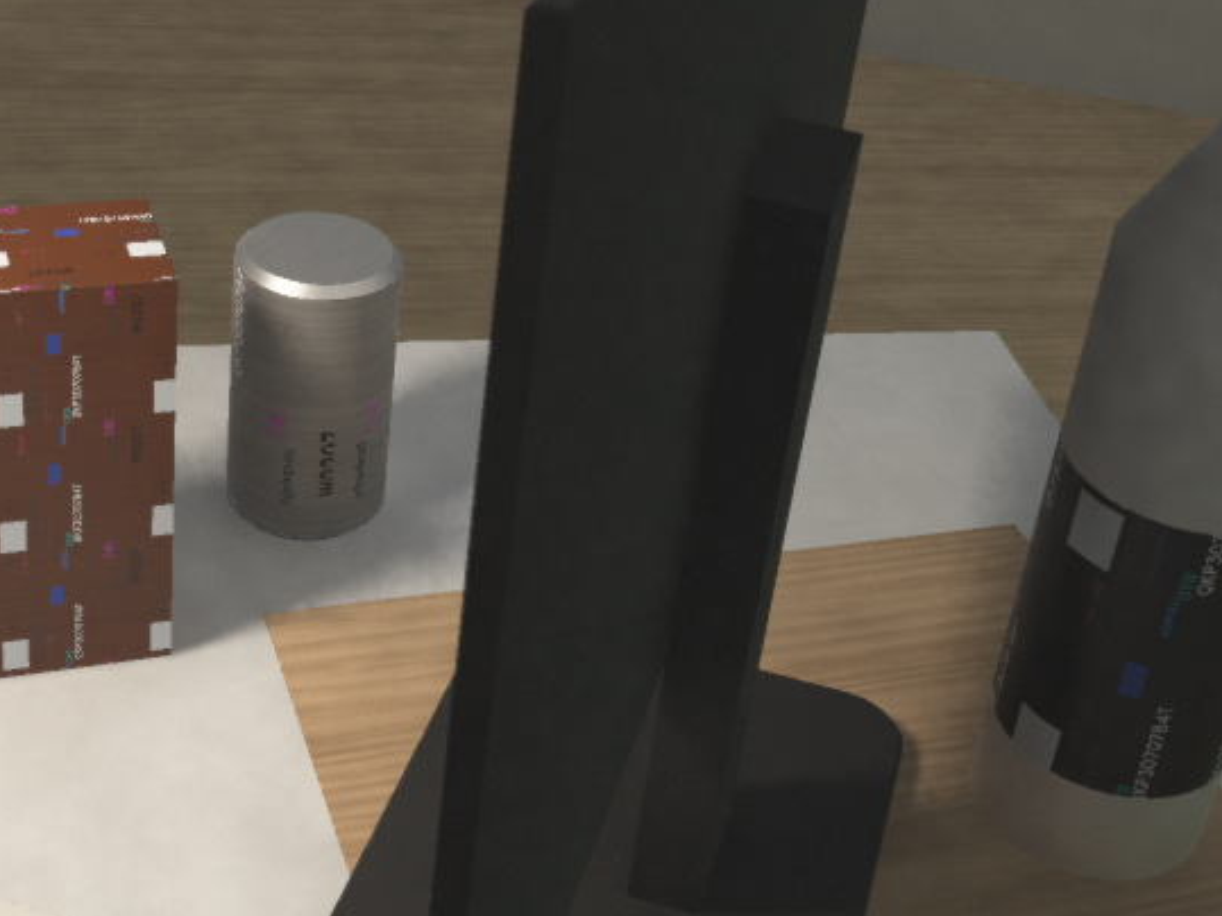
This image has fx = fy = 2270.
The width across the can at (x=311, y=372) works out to 6.4 cm.
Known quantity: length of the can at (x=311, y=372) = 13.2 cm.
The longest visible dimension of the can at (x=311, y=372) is 13.2 cm.
